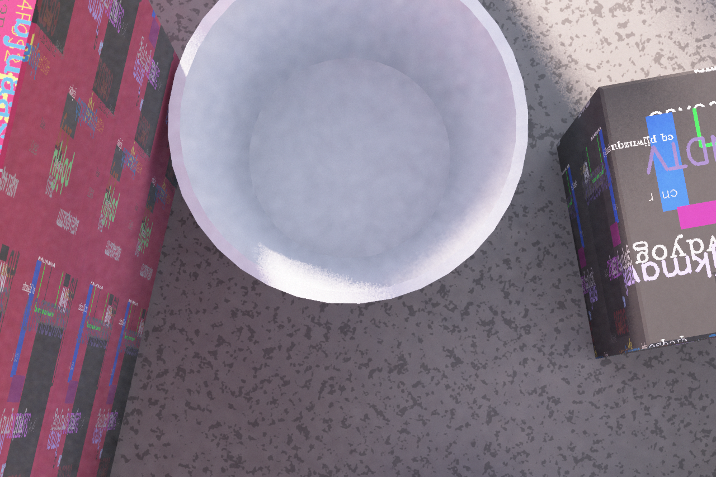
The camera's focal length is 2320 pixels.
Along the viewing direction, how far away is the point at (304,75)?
Approximately 66.5 cm.
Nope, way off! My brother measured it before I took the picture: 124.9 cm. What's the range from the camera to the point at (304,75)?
124.9 cm.
